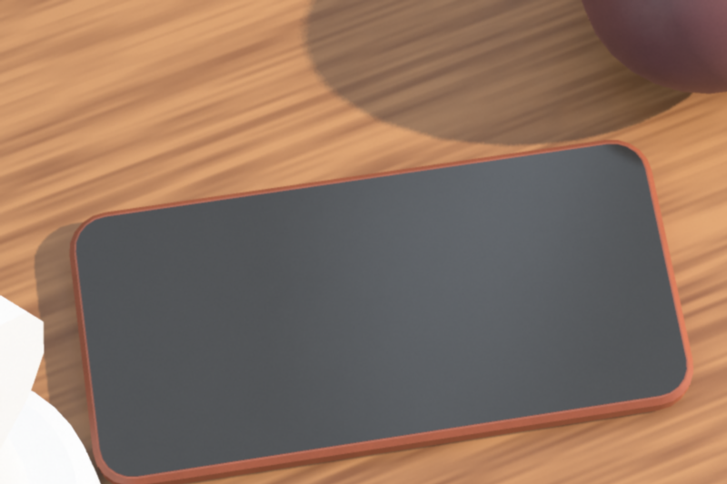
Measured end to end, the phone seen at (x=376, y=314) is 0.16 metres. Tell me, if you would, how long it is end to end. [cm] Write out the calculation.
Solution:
True span = 16.0 cm (as stated)
Answer: 16.0 cm
